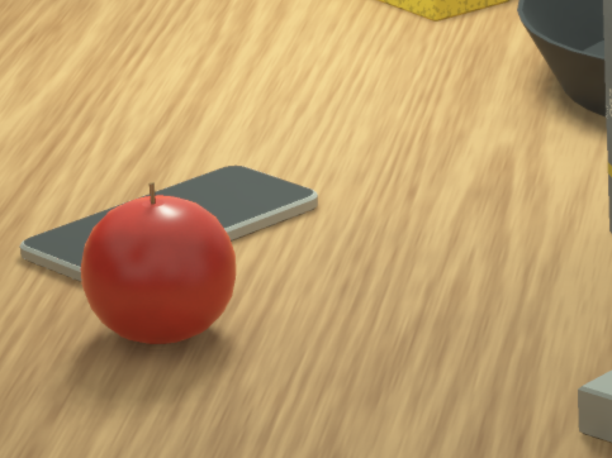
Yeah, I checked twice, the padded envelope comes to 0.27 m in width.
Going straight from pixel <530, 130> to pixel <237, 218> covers 0.2 m.
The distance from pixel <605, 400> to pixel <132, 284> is 0.24 m.
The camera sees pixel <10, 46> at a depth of 1.96 m.
